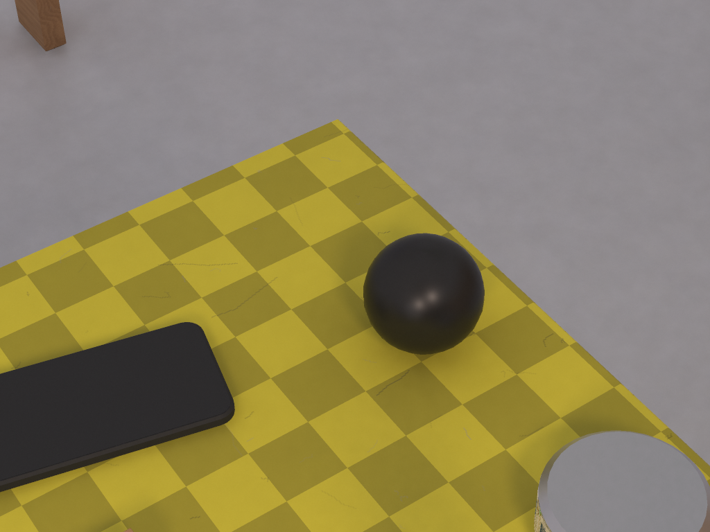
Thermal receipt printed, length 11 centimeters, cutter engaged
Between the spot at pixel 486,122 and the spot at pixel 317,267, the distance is 134 centimeters.
